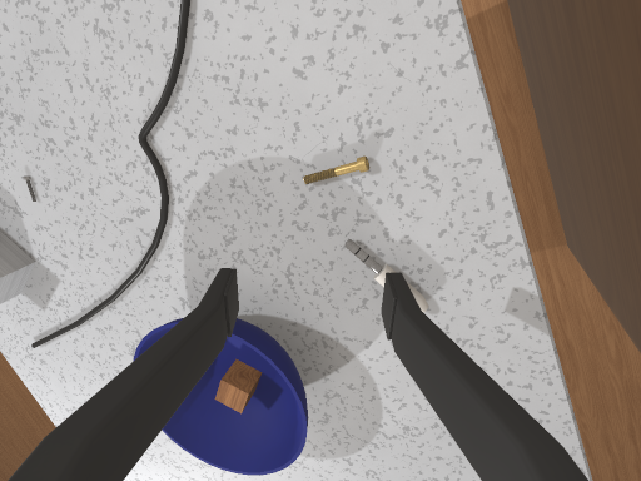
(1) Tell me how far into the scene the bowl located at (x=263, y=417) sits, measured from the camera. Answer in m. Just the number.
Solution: 0.339
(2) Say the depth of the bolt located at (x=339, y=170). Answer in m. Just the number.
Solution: 0.241
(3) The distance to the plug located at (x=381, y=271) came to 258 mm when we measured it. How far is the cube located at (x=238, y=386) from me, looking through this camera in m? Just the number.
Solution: 0.314
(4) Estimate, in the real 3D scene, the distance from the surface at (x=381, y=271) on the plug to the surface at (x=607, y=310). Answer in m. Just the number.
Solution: 1.202
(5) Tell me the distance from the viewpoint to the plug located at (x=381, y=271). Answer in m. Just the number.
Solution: 0.258
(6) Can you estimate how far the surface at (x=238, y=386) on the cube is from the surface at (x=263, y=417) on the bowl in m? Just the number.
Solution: 0.048
